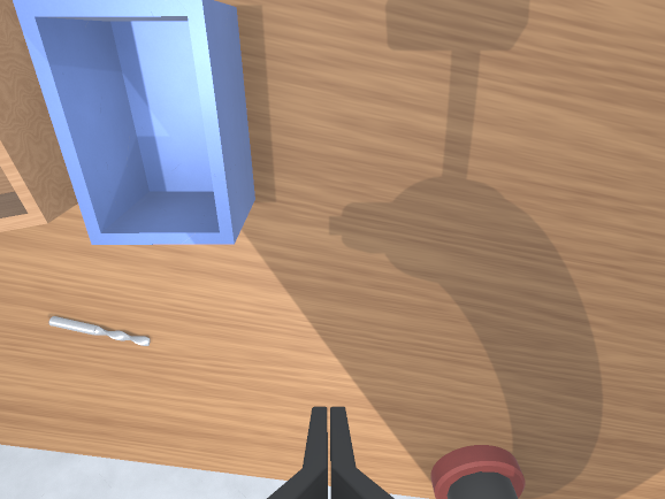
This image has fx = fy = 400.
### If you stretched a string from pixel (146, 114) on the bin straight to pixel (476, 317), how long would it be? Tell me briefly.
Straight-line distance, pixel (146, 114) on the bin to pixel (476, 317): 27.8 cm.

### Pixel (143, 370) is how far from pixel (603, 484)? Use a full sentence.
The direct distance between pixel (603, 484) and pixel (143, 370) works out to 48.3 cm.

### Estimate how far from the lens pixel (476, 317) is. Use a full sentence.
The depth of pixel (476, 317) is 32.2 cm.

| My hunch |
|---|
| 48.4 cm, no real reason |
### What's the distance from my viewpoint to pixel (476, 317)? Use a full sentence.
Seen from the camera, pixel (476, 317) lies at a depth of 32.2 cm.

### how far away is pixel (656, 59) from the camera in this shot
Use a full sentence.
Seen from the camera, pixel (656, 59) lies at a depth of 23.5 cm.

